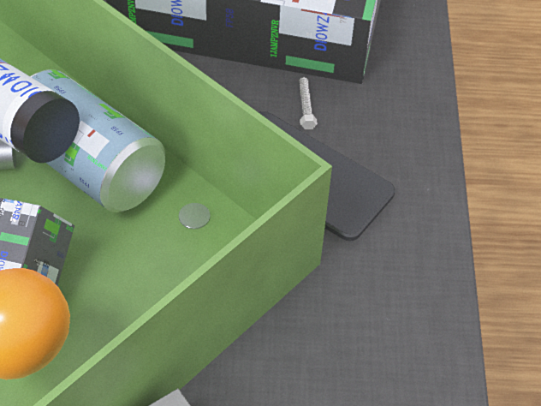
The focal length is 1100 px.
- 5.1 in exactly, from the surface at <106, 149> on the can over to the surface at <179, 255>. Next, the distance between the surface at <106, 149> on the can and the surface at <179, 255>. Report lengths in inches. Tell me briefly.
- According to the information above, 5.1 in.
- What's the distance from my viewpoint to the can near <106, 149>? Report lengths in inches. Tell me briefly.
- 41.2 in from the camera.
